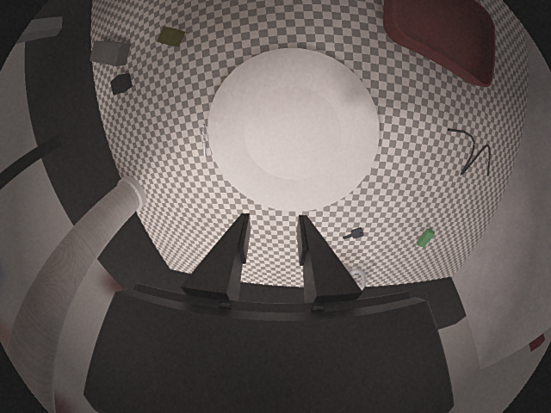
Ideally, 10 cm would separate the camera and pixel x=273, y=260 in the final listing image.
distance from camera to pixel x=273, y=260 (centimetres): 43
